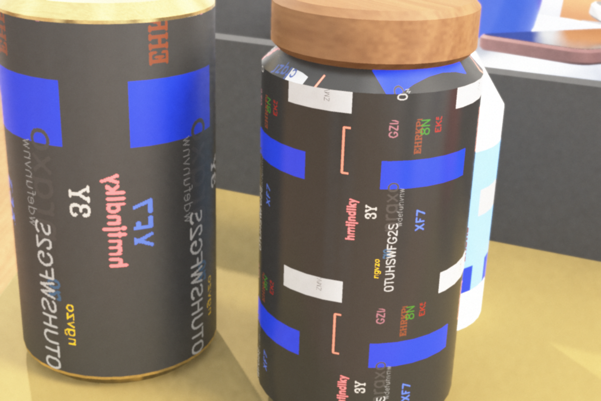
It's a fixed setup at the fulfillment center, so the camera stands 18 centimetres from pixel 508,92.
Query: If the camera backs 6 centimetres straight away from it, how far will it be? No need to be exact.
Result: 24 centimetres
